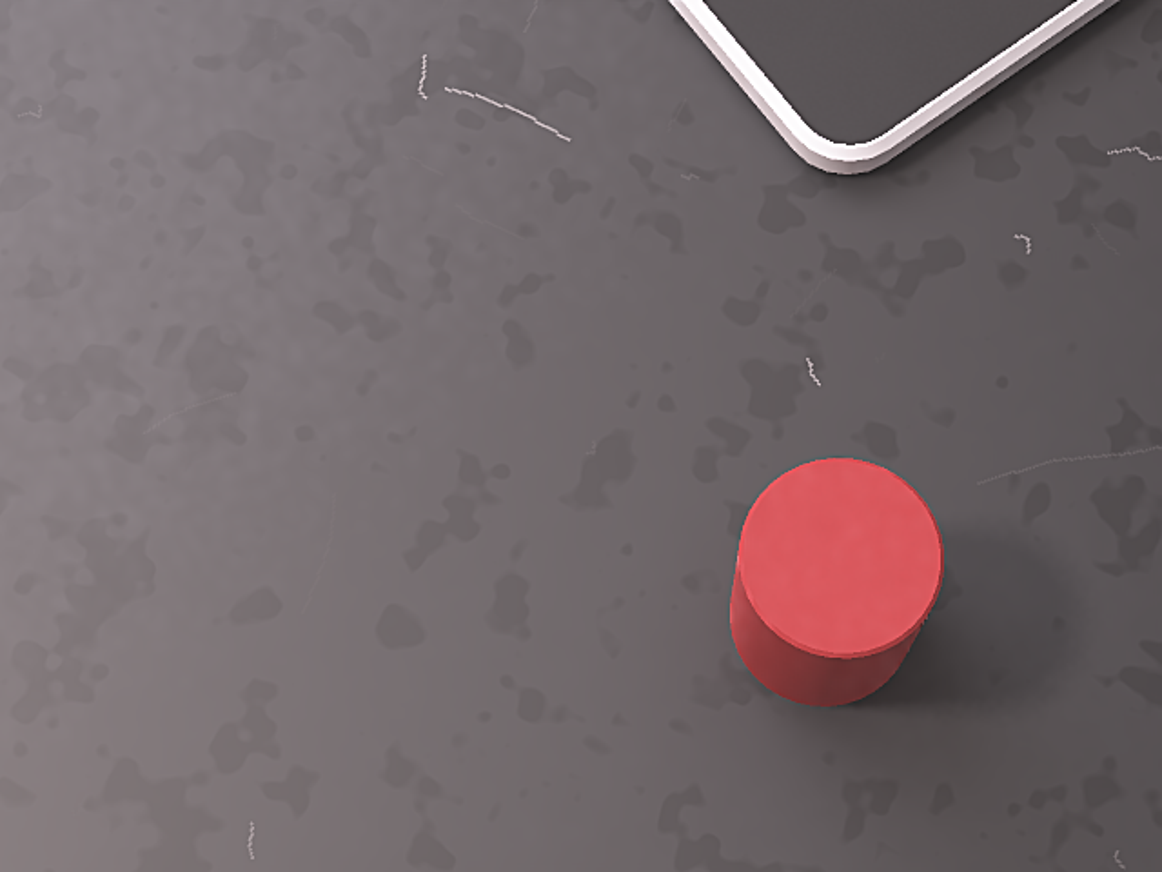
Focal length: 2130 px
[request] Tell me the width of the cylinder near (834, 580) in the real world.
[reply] 0.027m
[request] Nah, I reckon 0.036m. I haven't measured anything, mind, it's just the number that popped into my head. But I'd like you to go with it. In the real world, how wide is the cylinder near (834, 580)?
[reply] 0.027m
